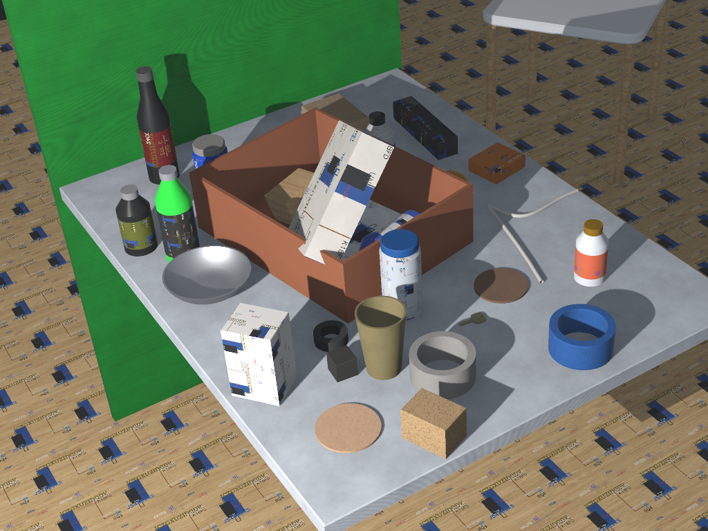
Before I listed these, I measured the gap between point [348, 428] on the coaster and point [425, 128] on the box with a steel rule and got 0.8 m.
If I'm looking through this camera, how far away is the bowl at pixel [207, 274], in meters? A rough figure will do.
2 m
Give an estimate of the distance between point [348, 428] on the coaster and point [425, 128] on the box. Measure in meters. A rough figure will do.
0.8 m
